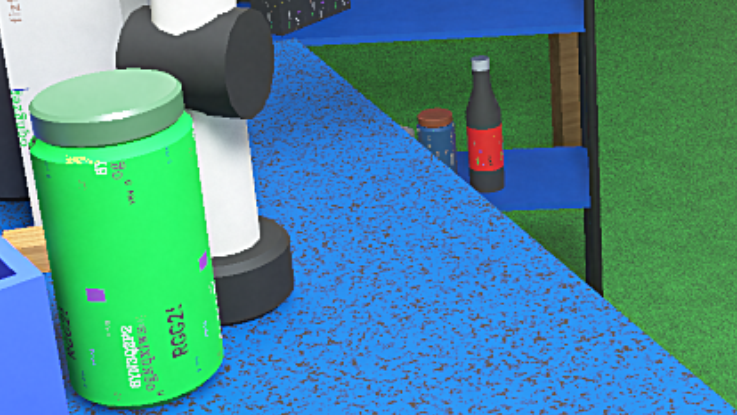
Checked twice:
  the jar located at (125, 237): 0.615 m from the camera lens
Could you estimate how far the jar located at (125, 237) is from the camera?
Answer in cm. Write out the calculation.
Depth = 61.5 cm (from the question)
So the depth is 61.5 cm.
